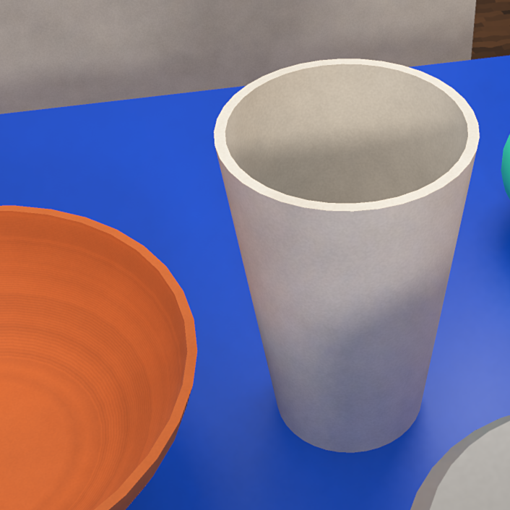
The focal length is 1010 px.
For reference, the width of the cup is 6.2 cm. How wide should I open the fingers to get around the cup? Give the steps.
True size ≈ 6.2 cm (from the question)
Answer: 6.2 cm
